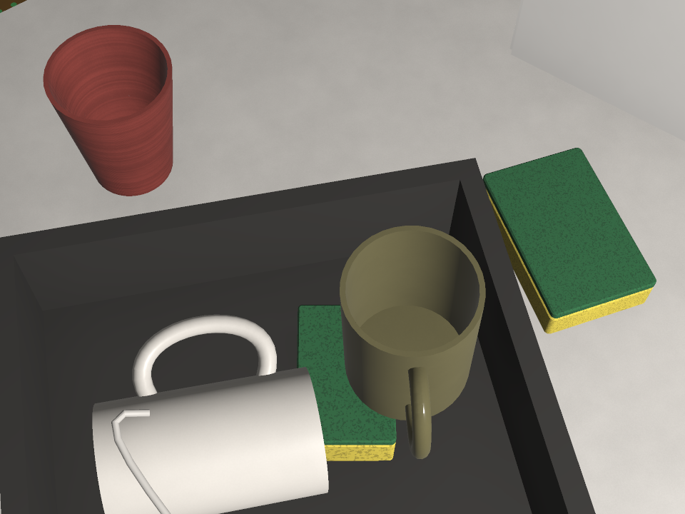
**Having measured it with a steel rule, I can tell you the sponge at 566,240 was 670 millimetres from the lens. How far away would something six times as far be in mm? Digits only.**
4020

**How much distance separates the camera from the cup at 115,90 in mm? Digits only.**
707

